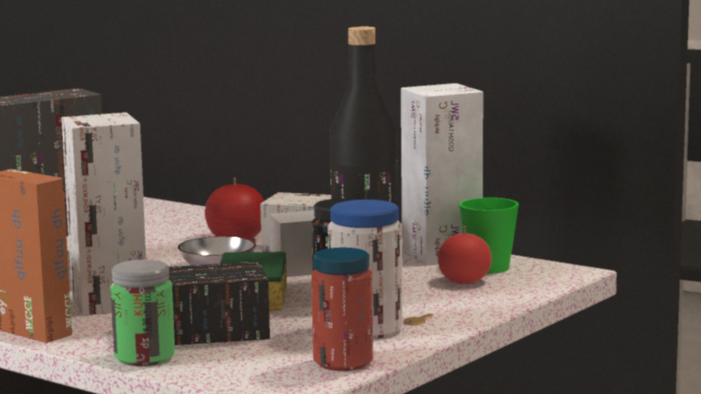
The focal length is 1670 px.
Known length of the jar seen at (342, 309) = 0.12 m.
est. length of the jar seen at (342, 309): 0.12 m.
